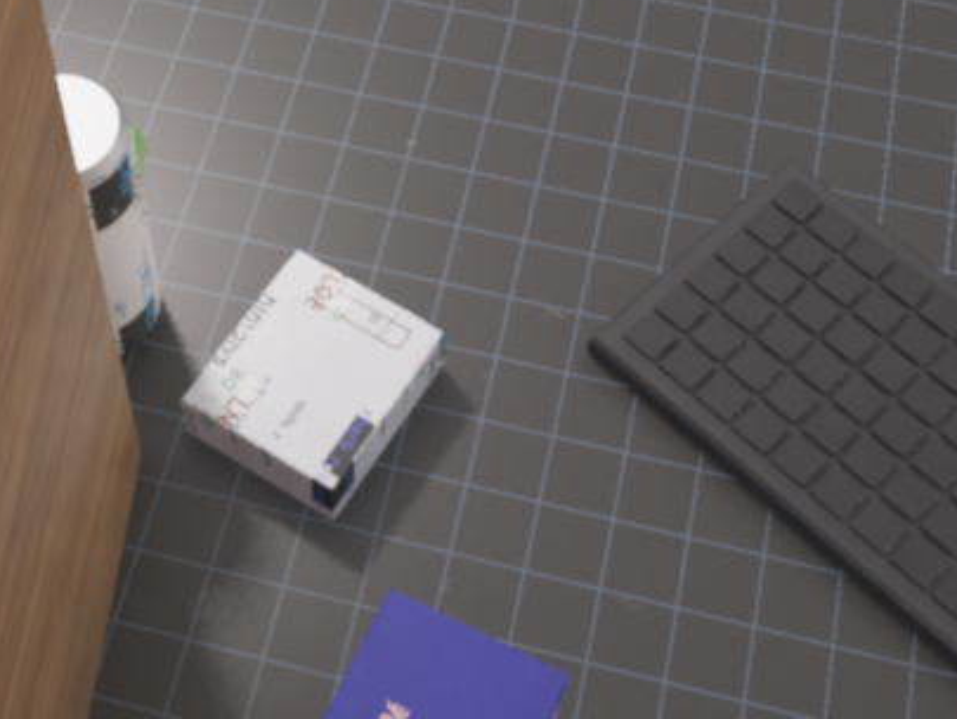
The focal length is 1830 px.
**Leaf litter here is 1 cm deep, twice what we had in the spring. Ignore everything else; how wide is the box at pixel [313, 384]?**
around 7.5 cm

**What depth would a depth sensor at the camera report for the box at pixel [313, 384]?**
around 72.2 cm

